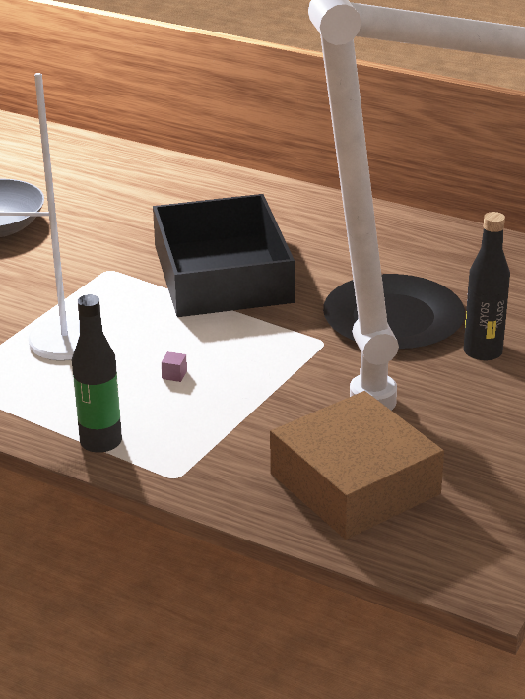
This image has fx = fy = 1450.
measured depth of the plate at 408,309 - 233 centimetres.
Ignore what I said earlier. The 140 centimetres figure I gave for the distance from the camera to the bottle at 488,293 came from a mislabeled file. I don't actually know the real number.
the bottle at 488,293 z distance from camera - 214 centimetres.
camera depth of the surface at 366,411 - 198 centimetres.
